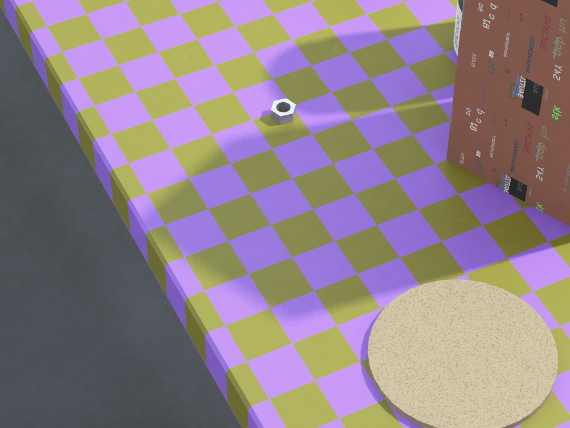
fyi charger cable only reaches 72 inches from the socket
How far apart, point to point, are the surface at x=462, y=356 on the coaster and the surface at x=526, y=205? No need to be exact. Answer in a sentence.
The 3D distance between the surface at x=462, y=356 on the coaster and the surface at x=526, y=205 comes to 4 inches.
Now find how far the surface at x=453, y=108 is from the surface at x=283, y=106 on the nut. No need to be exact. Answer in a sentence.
As the crow flies, the surface at x=283, y=106 on the nut to the surface at x=453, y=108 is 4 inches.
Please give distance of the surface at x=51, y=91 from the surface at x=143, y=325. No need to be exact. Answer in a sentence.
The 3D distance between the surface at x=51, y=91 and the surface at x=143, y=325 comes to 31 inches.
